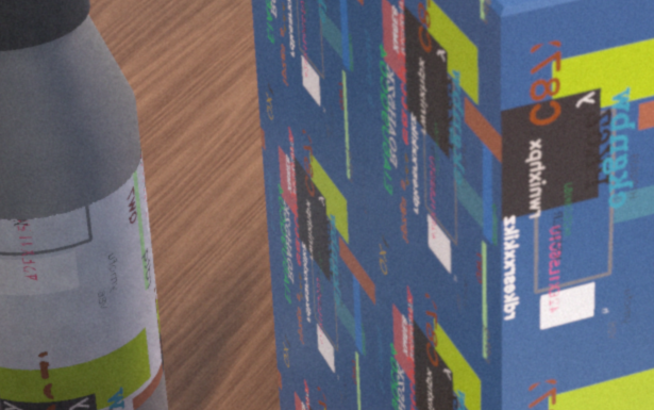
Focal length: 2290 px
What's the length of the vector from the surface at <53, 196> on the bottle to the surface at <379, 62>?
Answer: About 10.8 cm apart.
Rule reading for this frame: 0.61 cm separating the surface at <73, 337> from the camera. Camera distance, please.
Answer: 0.61 cm can't be right. It looks like about 44 cm.
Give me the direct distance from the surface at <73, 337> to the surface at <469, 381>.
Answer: I get 13.2 cm.
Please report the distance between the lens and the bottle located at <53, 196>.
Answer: 42.3 cm, roughly.
